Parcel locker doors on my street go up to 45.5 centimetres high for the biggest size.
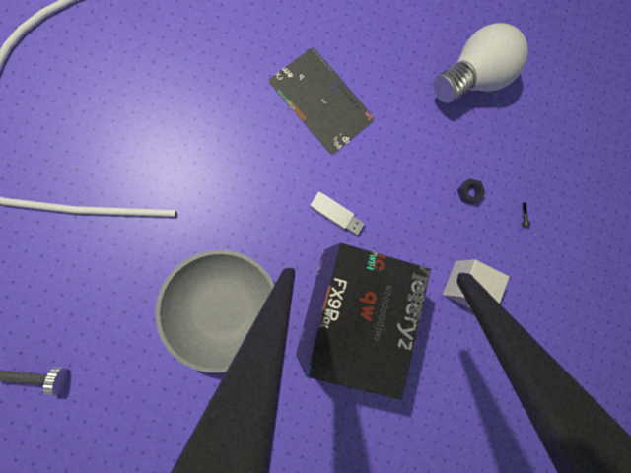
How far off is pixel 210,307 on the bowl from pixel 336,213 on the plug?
About 12.7 centimetres.
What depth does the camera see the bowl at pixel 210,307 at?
About 29 centimetres.
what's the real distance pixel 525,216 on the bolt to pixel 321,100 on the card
About 21.3 centimetres.
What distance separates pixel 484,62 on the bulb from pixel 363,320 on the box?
About 23.5 centimetres.
